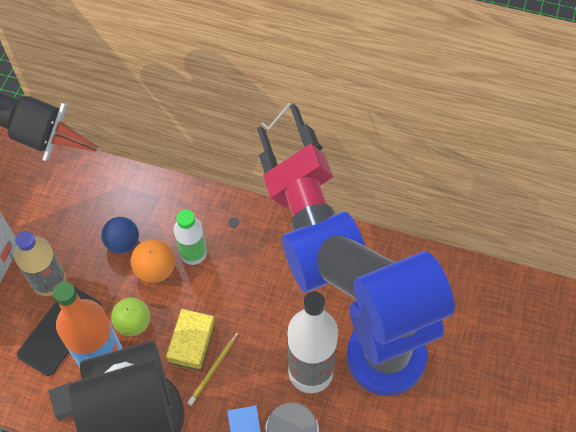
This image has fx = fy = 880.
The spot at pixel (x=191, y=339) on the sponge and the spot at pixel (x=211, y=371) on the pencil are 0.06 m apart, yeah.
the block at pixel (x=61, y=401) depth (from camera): 1.36 m
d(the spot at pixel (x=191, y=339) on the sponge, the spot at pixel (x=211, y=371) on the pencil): 0.06 m
